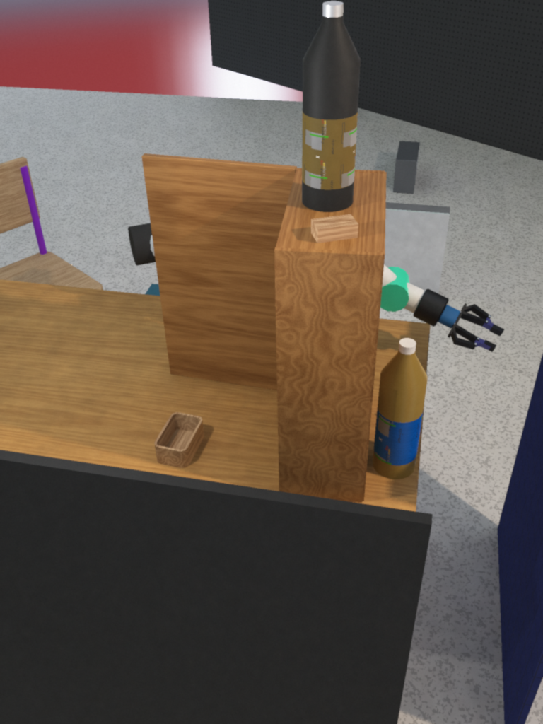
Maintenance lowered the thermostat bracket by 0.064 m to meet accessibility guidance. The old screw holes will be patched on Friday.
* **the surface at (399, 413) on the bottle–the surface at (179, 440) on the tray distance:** 0.494 m
